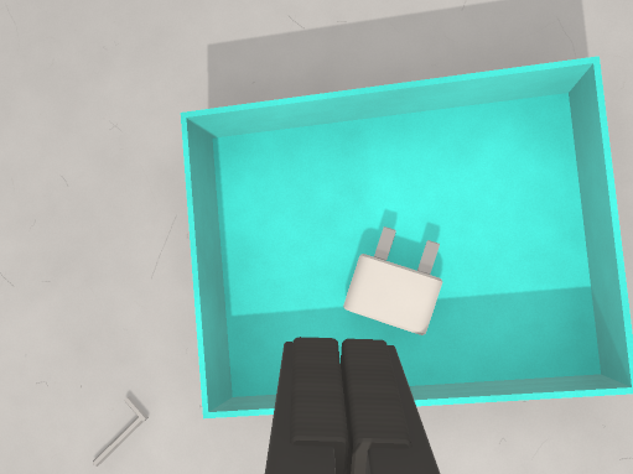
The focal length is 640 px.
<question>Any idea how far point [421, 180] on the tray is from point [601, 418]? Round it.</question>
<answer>Roughly 6 in.</answer>
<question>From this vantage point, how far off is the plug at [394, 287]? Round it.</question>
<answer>12 in from the camera.</answer>
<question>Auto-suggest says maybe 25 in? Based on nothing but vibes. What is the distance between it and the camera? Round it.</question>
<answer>12 in.</answer>
